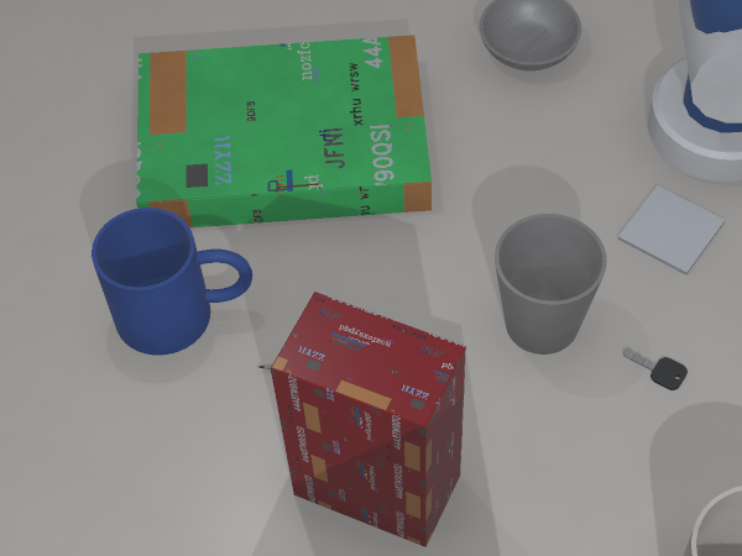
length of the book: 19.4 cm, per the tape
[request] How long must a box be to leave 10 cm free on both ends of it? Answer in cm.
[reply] 39.4
